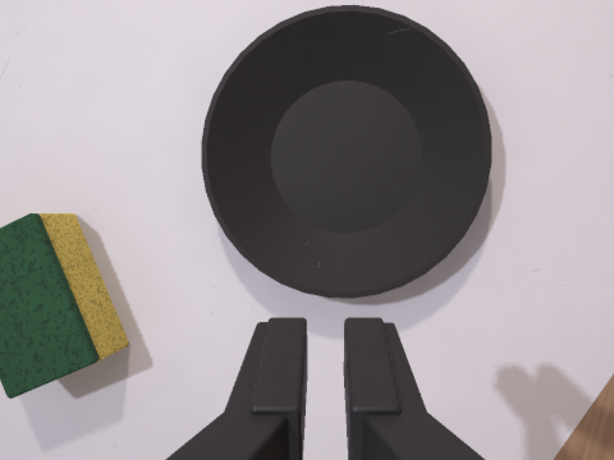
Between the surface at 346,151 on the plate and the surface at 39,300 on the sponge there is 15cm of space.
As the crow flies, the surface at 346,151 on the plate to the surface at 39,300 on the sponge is 15cm.
